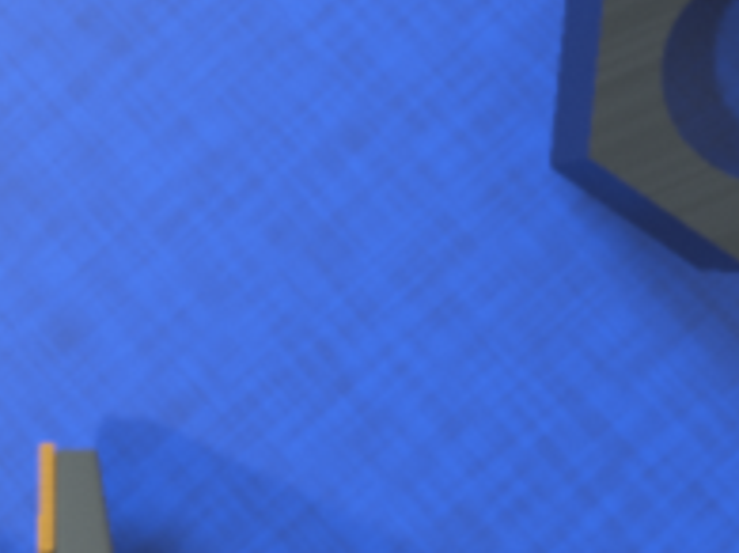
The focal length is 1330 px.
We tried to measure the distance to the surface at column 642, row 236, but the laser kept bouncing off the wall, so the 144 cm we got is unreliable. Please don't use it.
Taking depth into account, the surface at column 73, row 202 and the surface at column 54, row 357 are 2 cm apart.
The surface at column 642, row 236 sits 18 cm from the camera.
